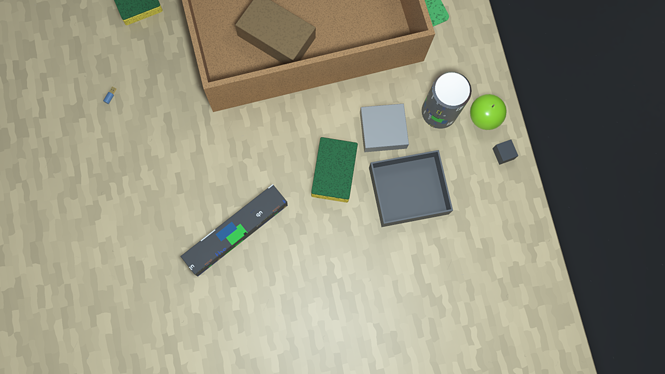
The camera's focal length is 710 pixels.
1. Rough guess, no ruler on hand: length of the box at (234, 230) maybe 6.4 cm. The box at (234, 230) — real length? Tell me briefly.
It's about 19.7 cm long.
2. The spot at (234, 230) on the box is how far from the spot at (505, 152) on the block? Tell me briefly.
Straight line: 49.5 cm.
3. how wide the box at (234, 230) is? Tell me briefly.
Looks like 4.5 cm.
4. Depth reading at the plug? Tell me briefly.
Somewhere near 127.5 cm.
